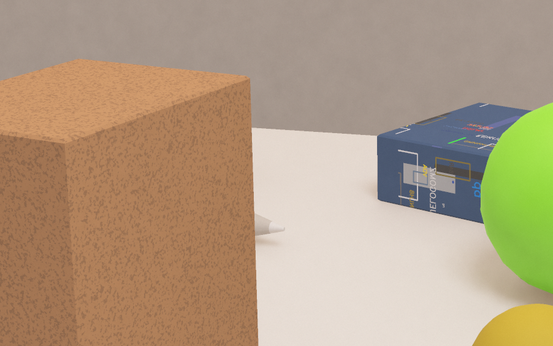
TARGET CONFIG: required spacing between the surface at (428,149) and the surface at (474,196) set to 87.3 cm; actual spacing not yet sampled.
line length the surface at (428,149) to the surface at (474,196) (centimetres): 2.7
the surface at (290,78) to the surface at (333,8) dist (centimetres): 22.6
